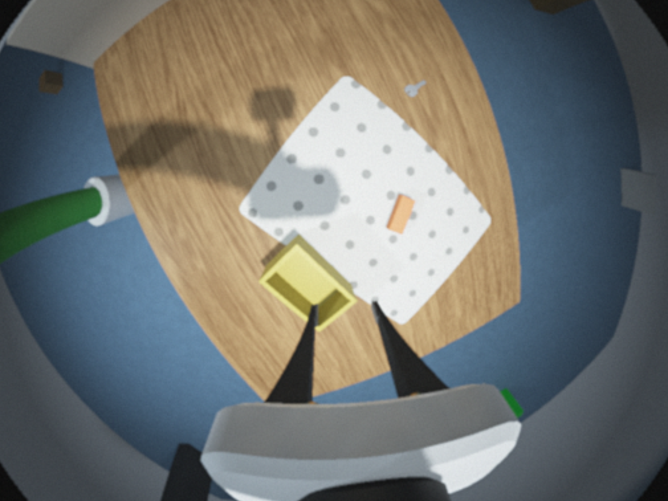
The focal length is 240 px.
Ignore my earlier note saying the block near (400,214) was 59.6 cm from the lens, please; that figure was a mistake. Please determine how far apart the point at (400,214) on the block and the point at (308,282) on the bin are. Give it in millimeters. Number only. 177
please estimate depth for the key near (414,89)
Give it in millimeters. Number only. 299
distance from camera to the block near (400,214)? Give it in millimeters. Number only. 344
